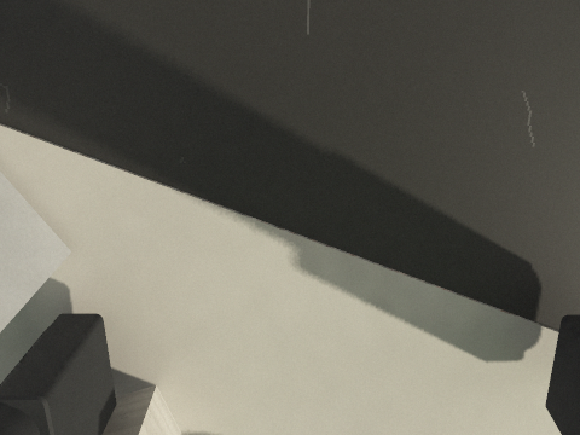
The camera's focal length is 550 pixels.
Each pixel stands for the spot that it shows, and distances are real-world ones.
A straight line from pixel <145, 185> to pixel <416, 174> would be 6 cm long.
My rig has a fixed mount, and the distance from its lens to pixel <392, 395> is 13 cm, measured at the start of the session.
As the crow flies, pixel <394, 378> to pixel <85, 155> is 8 cm.
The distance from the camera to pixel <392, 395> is 13 cm.
